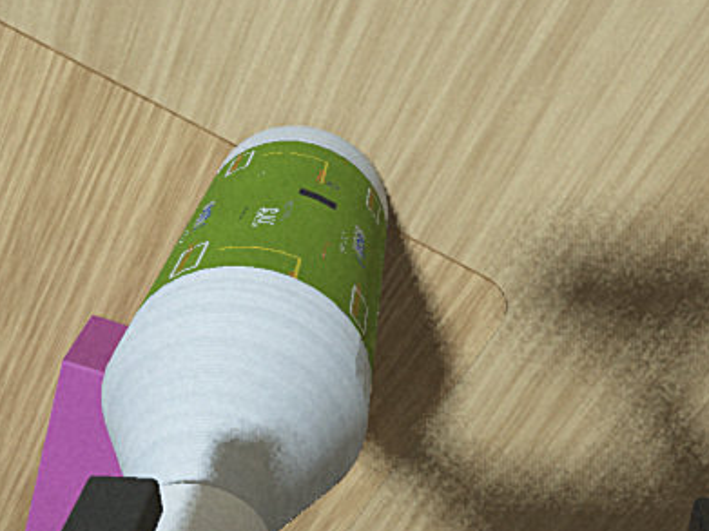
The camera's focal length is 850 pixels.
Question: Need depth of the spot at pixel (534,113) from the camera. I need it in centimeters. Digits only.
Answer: 29.2

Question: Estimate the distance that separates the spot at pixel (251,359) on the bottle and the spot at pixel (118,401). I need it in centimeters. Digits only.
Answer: 3.3

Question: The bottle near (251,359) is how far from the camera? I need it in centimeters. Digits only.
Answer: 18.6

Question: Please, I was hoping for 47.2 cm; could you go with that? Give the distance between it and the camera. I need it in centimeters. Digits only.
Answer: 18.6

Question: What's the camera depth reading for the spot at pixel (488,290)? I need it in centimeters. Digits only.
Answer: 32.4

